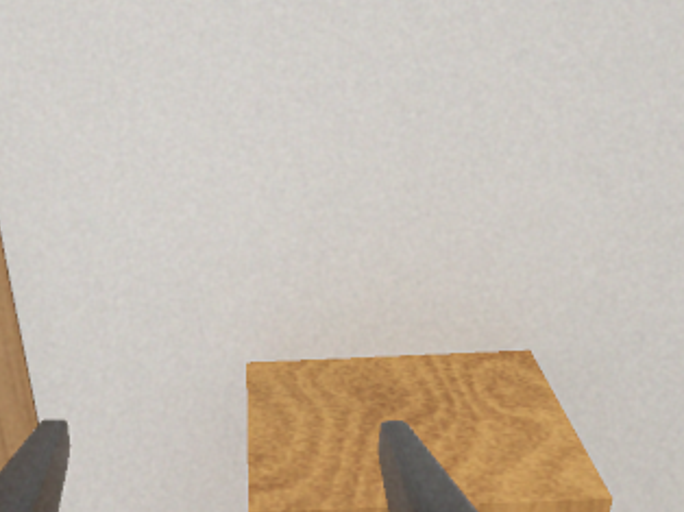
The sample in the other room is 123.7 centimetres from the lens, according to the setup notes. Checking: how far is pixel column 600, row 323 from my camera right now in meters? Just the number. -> 0.188
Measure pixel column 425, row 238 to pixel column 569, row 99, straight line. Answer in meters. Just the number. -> 0.036
